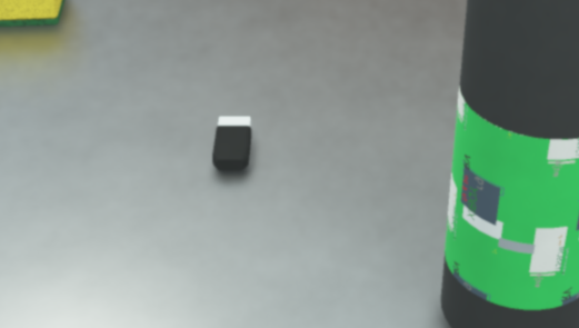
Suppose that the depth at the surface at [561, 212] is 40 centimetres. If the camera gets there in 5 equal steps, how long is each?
8 centimetres
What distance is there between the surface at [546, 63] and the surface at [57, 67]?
about 38.3 centimetres
